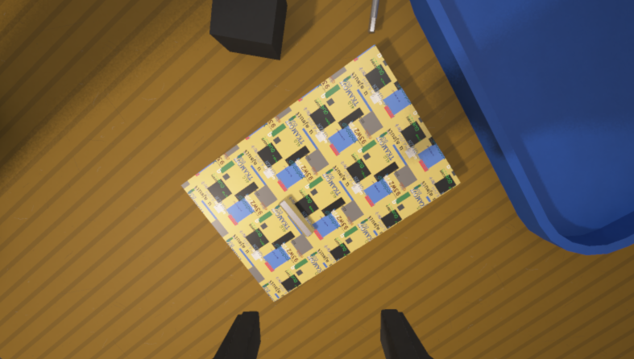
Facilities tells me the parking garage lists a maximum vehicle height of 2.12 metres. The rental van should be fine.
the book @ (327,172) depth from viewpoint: 0.22 metres
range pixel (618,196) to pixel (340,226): 0.24 metres
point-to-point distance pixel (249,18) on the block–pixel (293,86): 0.06 metres
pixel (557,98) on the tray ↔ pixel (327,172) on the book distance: 0.2 metres
